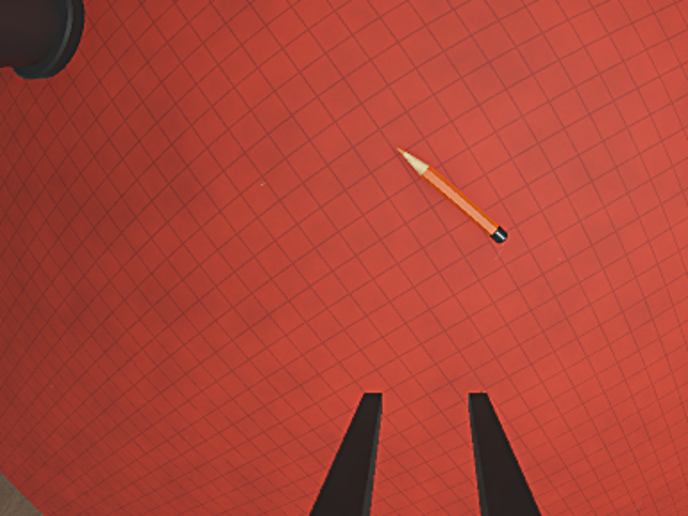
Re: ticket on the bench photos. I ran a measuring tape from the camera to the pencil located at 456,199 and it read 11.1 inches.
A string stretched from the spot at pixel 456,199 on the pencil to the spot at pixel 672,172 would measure 6.2 inches.
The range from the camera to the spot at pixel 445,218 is 11.7 inches.
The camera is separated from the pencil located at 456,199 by 11.1 inches.
